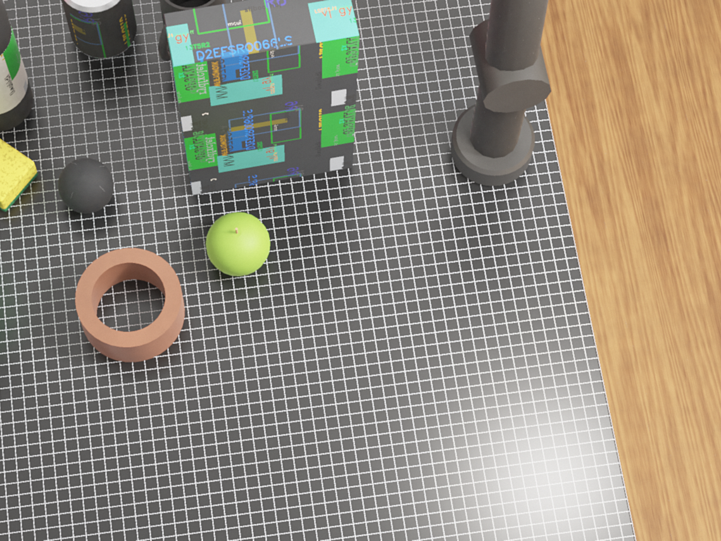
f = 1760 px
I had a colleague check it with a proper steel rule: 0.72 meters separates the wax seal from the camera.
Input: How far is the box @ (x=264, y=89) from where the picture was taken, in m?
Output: 1.71
